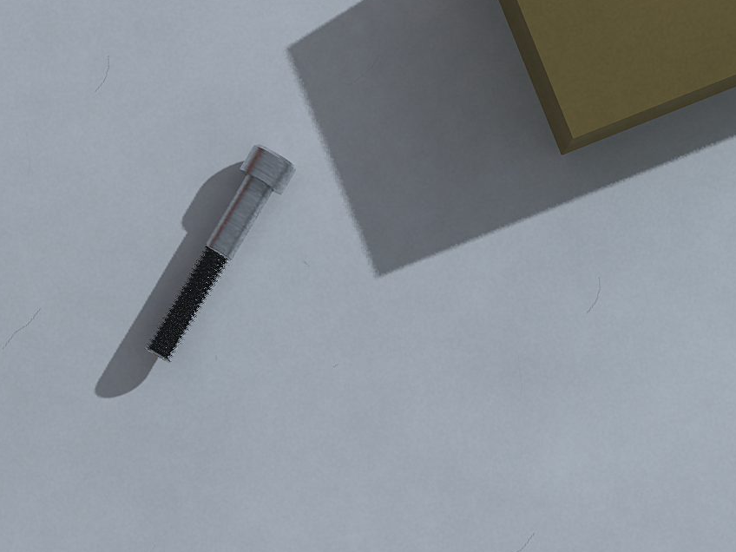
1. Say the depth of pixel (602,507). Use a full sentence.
Seen from the camera, pixel (602,507) lies at a depth of 510 millimeters.
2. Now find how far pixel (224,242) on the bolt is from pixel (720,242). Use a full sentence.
As the crow flies, pixel (224,242) on the bolt to pixel (720,242) is 94 millimeters.
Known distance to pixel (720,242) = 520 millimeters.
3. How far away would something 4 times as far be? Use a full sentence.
That comes to 2080 millimeters.
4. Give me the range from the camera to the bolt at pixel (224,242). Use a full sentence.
The depth of the bolt at pixel (224,242) is 511 millimeters.
